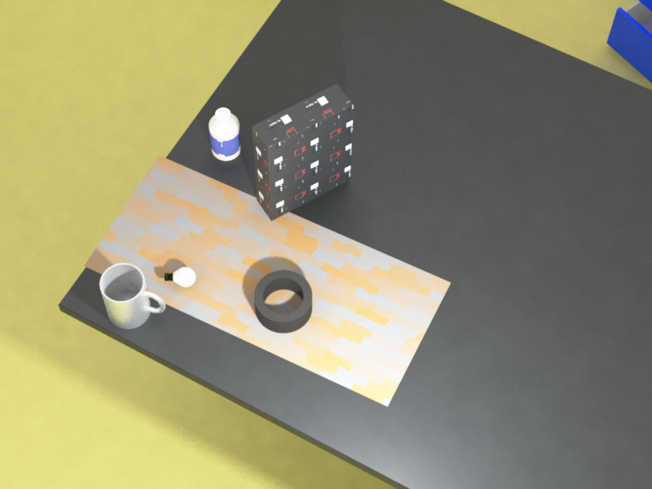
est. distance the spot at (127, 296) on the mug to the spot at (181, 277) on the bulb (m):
0.11
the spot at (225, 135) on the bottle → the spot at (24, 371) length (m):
1.01
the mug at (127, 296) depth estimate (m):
2.56
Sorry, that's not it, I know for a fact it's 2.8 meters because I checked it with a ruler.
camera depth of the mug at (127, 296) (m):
2.8
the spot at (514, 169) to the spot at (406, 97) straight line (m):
0.3
